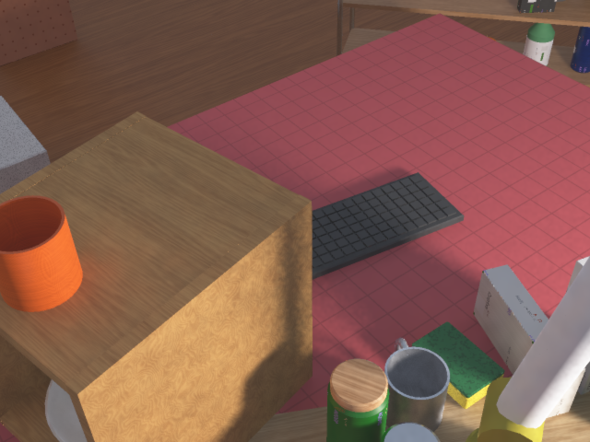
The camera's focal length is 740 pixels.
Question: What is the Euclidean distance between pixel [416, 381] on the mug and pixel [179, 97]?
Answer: 191.8 centimetres.

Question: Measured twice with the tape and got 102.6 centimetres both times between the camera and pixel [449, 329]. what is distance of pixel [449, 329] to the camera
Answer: 102.6 centimetres.

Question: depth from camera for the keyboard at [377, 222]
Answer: 120.9 centimetres.

